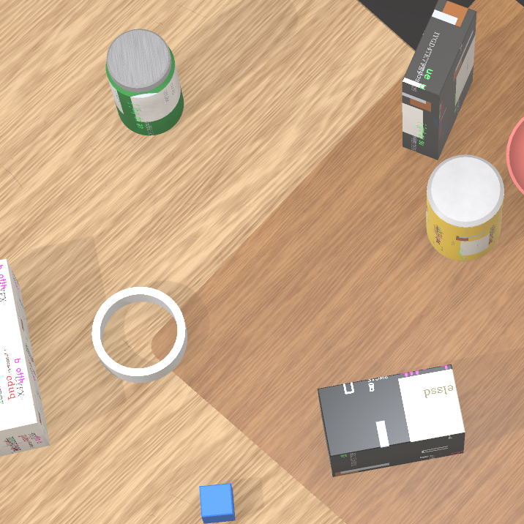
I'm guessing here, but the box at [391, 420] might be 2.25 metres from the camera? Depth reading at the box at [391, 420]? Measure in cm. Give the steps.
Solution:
Real span: about 12.9 cm
Endpoints: (324, 433), (459, 408)
Span in pixels = sqrt((459 - 324)^2 + (433 - 408)^2) = 137 px
Focal length: about 2450 px
Depth = focal length * real span / span in pixels = 2450 * 12.9 / 137 = 230.7 cm
